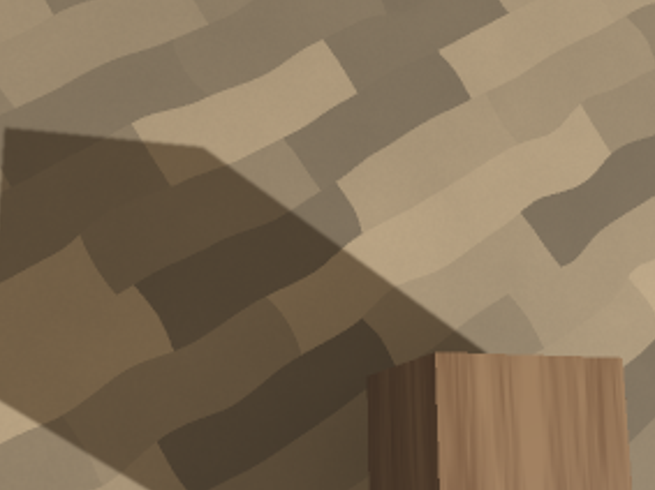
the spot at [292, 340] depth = 16 centimetres.
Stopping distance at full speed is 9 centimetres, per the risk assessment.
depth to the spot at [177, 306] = 16 centimetres.
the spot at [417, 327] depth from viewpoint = 17 centimetres.
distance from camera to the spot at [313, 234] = 17 centimetres.
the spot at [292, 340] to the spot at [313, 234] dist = 2 centimetres.
